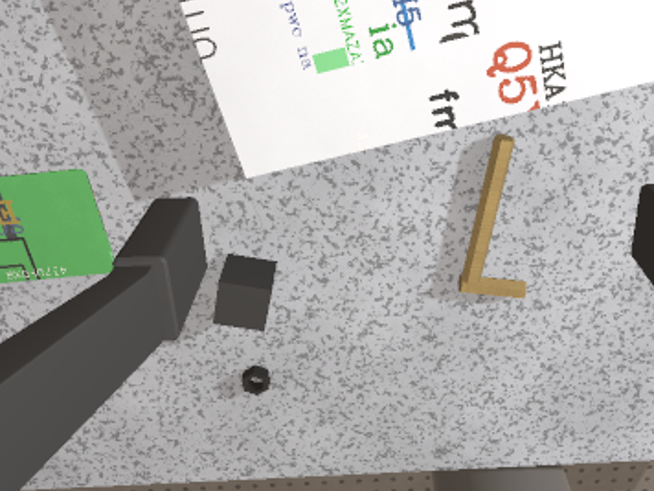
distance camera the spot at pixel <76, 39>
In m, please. The camera is 0.271 m from the spot at pixel <76, 39>.
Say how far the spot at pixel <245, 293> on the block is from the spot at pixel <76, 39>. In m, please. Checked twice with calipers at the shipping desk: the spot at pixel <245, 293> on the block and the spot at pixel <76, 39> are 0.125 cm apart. It looks closer to 0.125 m, so I'd double-check that 0.125 cm.
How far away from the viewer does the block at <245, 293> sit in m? Maybe 0.305 m.
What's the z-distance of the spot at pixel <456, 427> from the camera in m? The spot at pixel <456, 427> sits about 0.376 m away.
